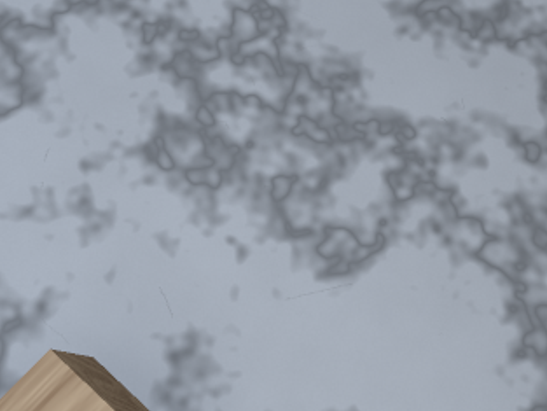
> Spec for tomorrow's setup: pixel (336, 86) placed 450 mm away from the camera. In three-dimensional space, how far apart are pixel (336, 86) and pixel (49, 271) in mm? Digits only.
111
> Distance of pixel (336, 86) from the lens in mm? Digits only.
206
